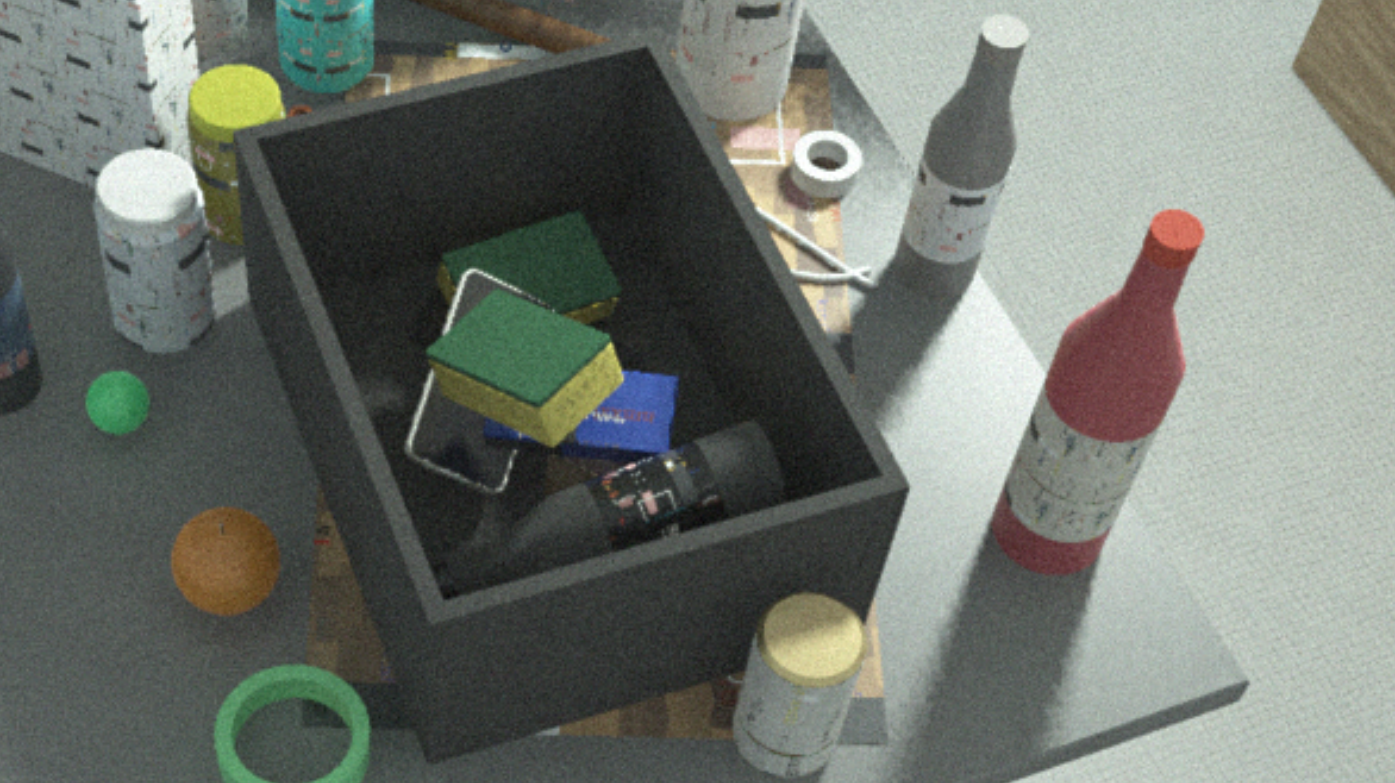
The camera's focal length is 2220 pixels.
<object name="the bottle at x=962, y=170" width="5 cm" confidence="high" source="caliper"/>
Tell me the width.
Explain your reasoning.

Physical size = 5.0 cm (from the question)
No estimate is needed, so the answer is 5.0 cm.
